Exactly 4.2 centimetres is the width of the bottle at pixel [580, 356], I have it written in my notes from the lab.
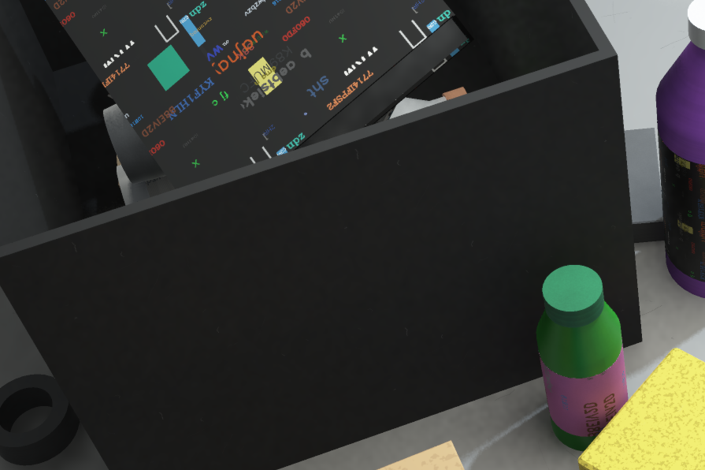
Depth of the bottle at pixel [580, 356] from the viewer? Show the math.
Real size = 4.2 cm (as stated)
Endpoints: (541, 363), (622, 351)
Apparent size = sqrt((622 - 541)^2 + (363 - 351)^2) = 82 px
Focal length: about 1530 px
Depth = focal length * real size / apparent size = 1530 * 4.2 / 82 = 78.4 cm
